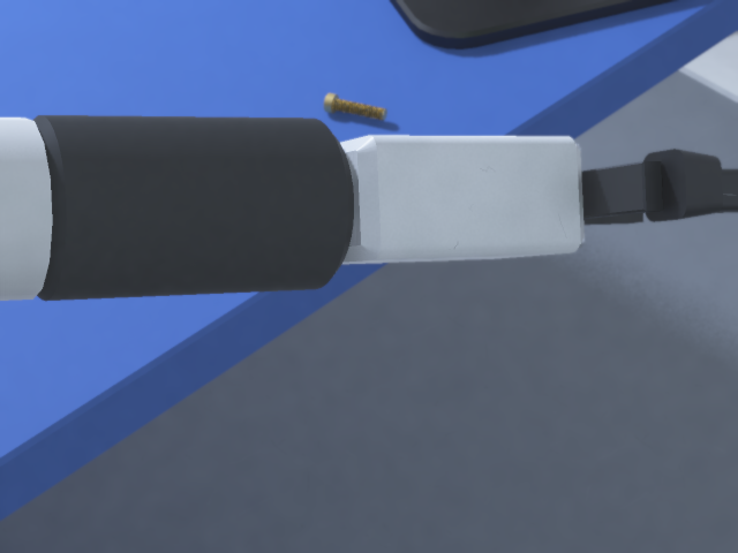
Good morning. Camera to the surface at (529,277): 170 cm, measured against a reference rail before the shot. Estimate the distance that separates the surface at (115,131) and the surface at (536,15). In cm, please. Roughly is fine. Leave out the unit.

40

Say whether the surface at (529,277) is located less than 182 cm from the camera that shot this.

yes

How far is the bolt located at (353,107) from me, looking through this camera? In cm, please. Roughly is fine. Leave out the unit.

64

